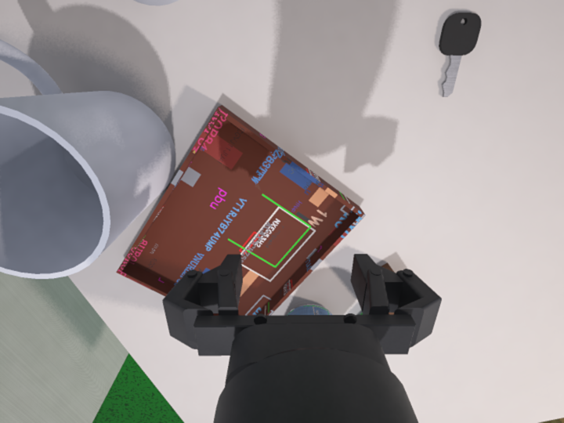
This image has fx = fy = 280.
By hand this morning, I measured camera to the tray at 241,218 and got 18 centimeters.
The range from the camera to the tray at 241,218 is 18 centimeters.
